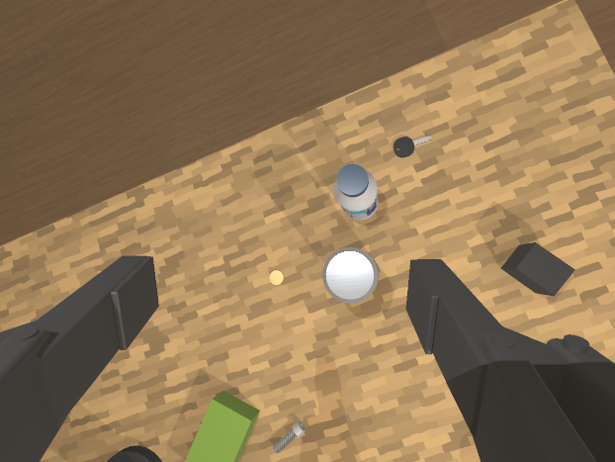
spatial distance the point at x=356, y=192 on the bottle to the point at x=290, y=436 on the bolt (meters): 0.318
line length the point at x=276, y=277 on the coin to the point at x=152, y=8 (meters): 1.424
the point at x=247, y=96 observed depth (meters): 1.387
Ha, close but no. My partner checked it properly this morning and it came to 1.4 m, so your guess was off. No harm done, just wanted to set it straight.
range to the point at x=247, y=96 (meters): 1.4
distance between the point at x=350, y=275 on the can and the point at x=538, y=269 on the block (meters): 0.209
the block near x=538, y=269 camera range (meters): 0.423
